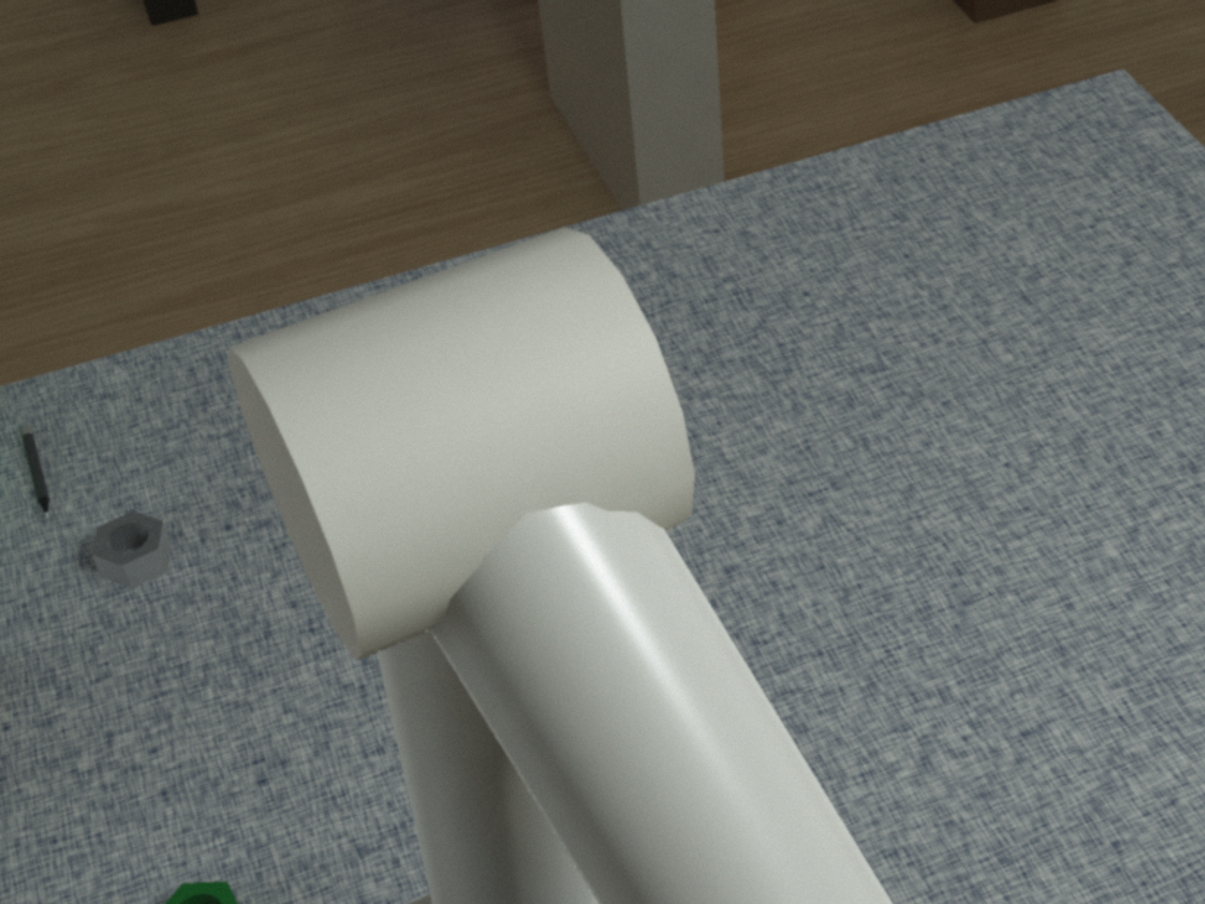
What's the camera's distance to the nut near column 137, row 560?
107.4 cm.
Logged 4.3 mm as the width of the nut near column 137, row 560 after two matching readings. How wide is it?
About 4.3 cm, going by the photo. Is 4.3 mm a typo?
